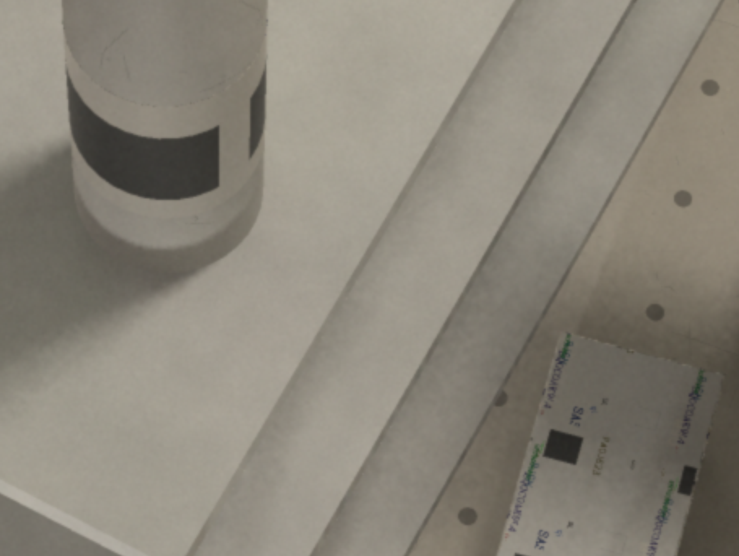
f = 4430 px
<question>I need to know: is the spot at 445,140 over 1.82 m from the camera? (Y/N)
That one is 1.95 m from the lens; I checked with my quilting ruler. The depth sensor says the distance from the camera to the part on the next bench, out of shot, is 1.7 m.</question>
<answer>Y</answer>
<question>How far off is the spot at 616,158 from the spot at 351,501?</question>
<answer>Approx. 0.23 m</answer>
